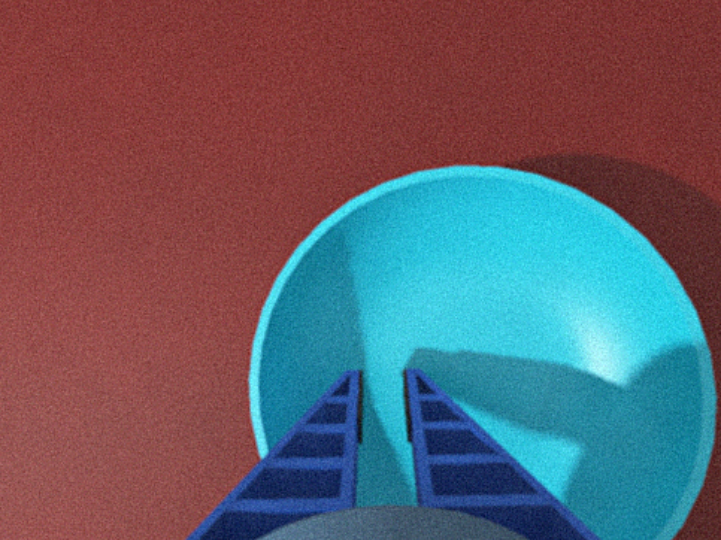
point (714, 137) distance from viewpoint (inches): 5.8
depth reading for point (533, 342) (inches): 5.9
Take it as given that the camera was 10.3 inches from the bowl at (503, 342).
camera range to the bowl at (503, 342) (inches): 10.3
